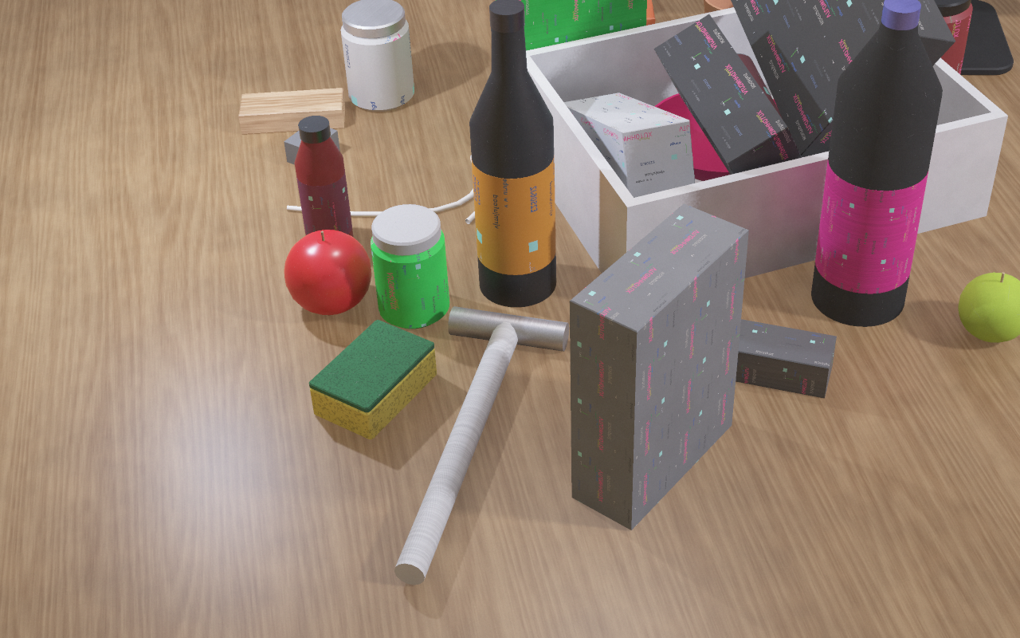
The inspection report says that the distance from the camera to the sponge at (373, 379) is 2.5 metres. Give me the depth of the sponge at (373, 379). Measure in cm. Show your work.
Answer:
Depth ≈ 250.0 cm, as given
There's nothing to calculate: the depth is 250.0 cm.
